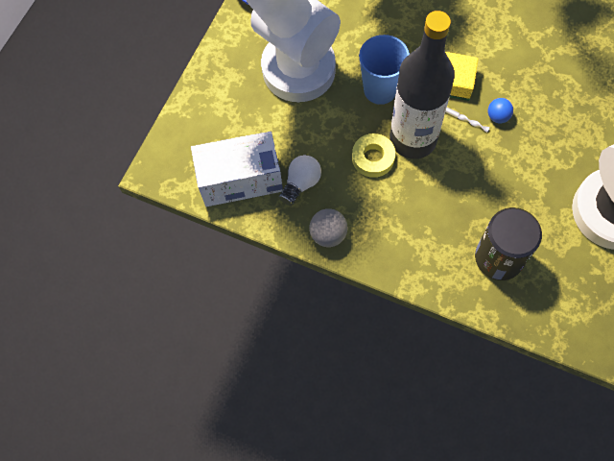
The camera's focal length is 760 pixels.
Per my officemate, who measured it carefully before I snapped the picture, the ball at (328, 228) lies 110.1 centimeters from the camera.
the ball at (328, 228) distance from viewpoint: 110.1 centimeters
